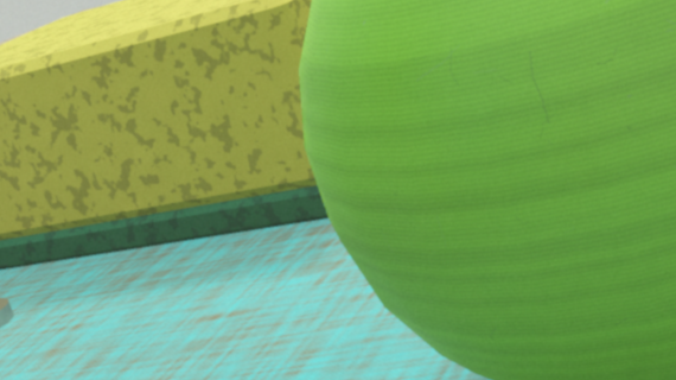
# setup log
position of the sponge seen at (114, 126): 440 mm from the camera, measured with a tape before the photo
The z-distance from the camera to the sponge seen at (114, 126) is 440 mm.
